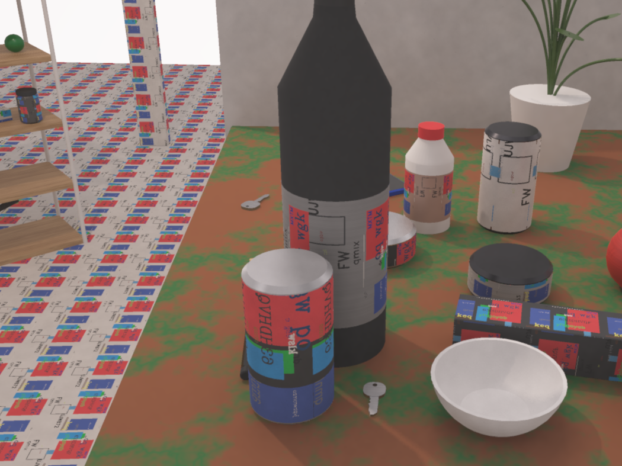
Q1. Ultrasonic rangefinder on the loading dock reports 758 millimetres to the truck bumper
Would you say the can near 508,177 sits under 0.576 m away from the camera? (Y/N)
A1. N.

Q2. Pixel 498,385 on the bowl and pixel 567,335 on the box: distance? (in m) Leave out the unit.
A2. 0.072

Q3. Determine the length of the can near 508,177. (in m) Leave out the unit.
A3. 0.132

